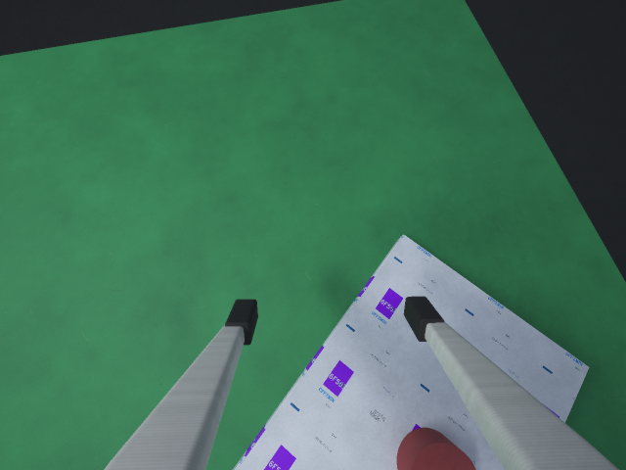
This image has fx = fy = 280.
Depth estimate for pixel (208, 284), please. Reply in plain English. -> The camera depth at pixel (208, 284) is 200 mm.
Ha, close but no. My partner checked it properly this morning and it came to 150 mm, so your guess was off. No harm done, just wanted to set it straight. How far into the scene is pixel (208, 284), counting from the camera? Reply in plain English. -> Relative to the camera, pixel (208, 284) sits at a depth of 150 mm.
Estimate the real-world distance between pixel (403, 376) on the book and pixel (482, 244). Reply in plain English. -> Between pixel (403, 376) on the book and pixel (482, 244), the distance is 88 mm.
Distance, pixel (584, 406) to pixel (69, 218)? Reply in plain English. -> Measured point to point, pixel (584, 406) and pixel (69, 218) are 292 mm apart.
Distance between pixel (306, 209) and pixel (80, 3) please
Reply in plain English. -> The direct distance between pixel (306, 209) and pixel (80, 3) works out to 1212 mm.
